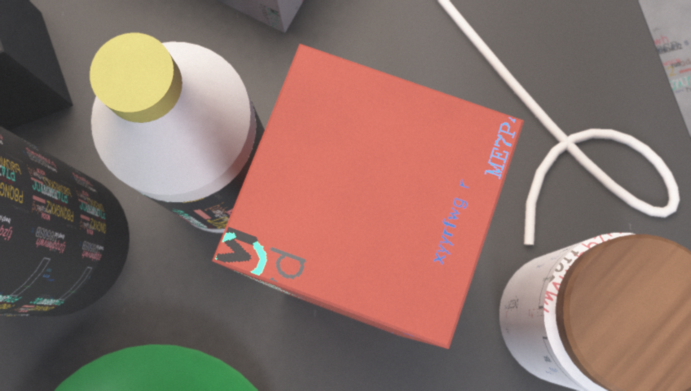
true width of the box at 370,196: 7cm
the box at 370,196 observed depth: 20cm
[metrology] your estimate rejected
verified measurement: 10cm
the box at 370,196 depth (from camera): 10cm
